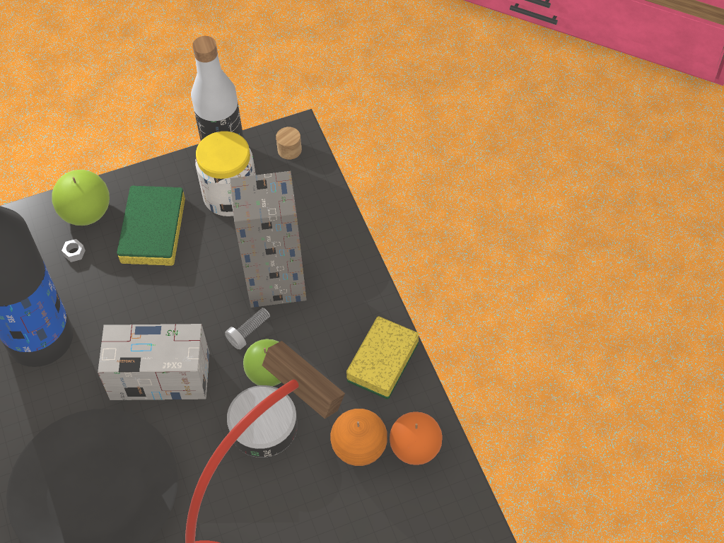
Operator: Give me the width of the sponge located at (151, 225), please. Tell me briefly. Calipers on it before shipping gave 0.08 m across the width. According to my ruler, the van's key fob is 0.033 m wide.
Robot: From what you told me, 0.08 m.
